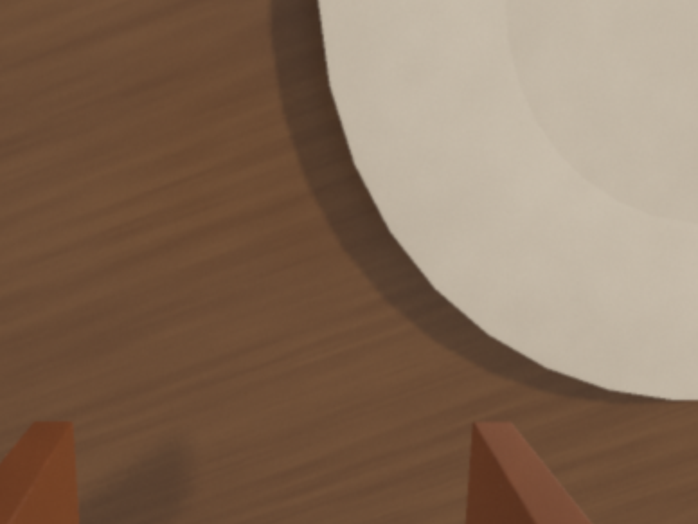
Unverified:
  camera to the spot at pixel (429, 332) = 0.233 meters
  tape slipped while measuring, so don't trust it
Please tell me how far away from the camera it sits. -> 0.205 meters.
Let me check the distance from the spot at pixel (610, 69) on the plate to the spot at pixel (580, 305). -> 0.068 meters.
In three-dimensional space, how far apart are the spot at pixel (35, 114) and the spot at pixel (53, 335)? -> 0.066 meters.
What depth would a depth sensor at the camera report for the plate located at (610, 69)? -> 0.185 meters.
